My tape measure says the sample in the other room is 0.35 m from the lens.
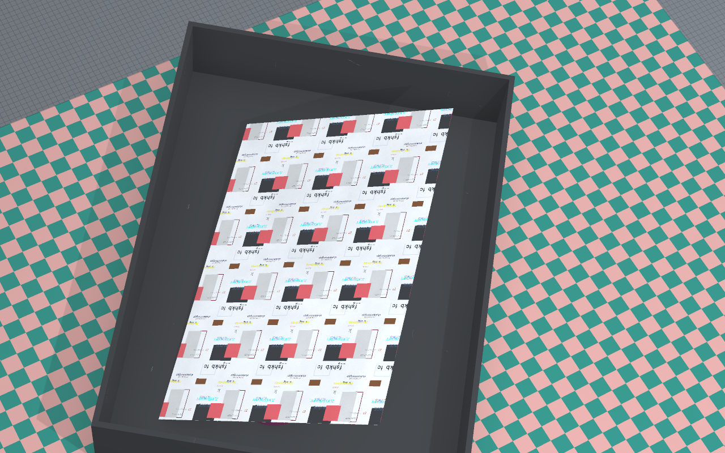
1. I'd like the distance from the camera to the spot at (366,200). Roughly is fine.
The depth is 1.4 m.
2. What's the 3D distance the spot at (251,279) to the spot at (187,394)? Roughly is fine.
0.1 m
